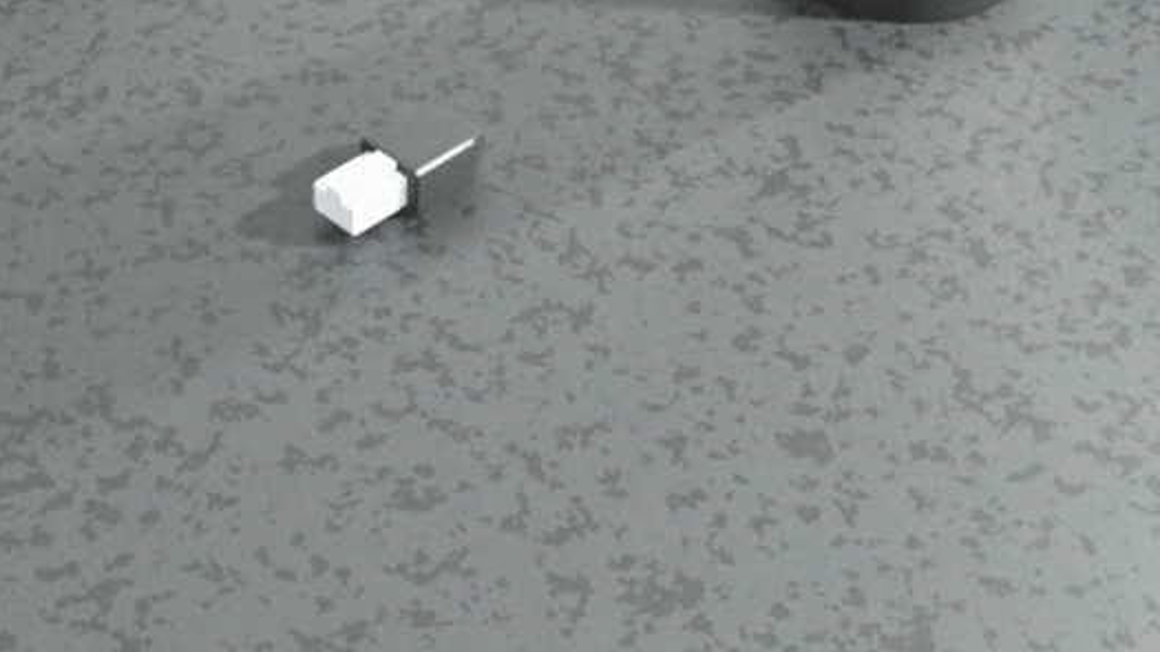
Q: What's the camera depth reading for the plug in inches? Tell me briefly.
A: About 19.9 inches from the camera.
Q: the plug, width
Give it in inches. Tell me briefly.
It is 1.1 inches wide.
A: I'll go with the given 1.1 inches.
